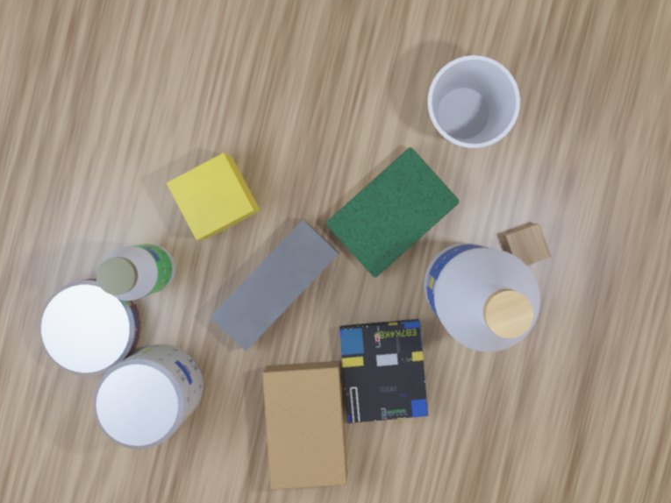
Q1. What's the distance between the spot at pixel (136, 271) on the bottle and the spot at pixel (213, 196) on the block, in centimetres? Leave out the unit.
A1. 10.6

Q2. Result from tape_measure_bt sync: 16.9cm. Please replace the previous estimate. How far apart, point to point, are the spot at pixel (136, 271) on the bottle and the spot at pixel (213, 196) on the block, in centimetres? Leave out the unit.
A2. 16.9

